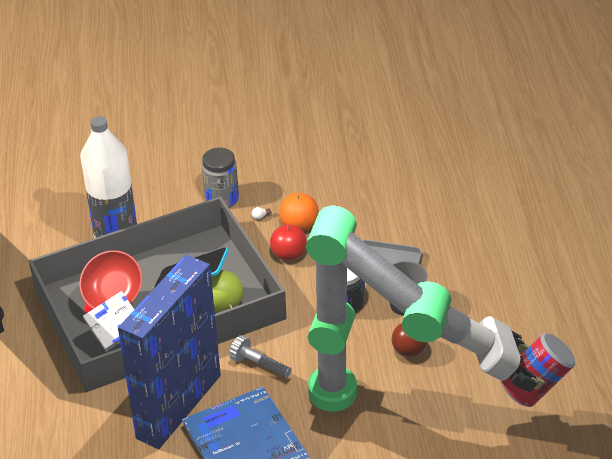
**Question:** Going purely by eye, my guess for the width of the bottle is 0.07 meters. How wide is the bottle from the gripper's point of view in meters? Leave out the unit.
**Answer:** 0.08

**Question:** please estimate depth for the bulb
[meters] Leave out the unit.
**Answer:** 2.89

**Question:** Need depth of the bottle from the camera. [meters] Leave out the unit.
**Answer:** 2.7

